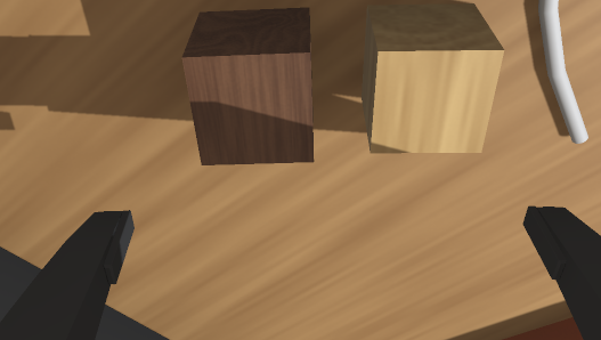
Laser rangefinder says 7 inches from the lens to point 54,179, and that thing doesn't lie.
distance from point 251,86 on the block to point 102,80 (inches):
2
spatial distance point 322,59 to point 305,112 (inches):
1
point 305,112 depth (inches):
5
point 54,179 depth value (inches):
7
